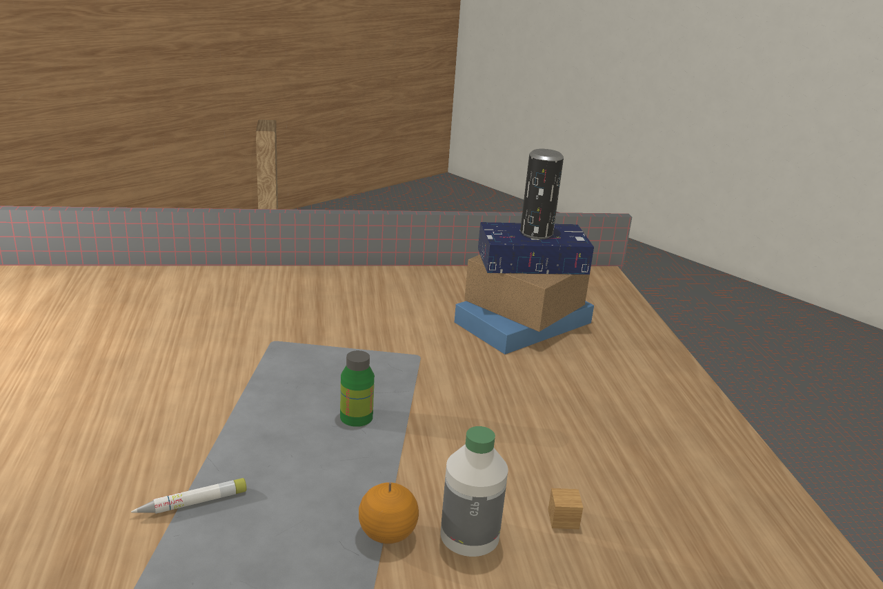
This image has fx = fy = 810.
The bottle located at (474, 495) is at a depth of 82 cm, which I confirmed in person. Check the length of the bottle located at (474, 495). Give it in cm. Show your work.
Distance = 82.0 cm (from the question)
Opposite edges: (468, 556), (481, 426)
Span in the image = sqrt((481 - 468)^2 + (556 - 426)^2) = 131 px
Actual span = distance * span in the image / focal length = 82.0 * 131 / 810 = 13.3 cm
